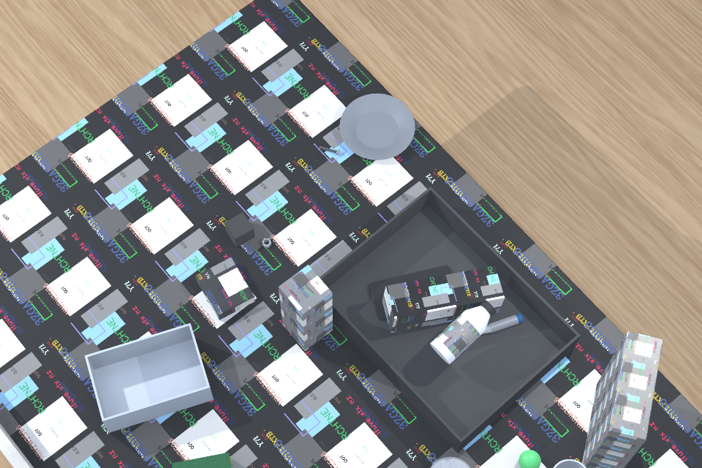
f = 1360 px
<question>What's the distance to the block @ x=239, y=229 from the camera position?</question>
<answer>2.59 m</answer>
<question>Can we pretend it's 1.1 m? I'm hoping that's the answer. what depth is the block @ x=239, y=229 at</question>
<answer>2.59 m</answer>
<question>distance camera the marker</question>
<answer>2.54 m</answer>
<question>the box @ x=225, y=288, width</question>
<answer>0.08 m</answer>
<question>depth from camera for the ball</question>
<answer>2.42 m</answer>
